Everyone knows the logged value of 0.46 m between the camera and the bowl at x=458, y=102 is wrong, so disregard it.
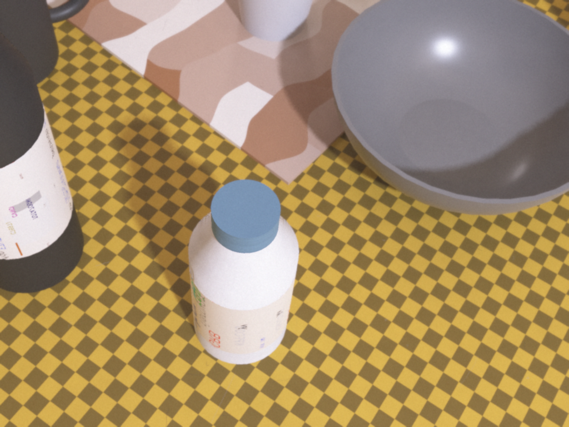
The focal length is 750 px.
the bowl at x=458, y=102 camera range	0.509 m
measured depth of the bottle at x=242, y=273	0.33 m
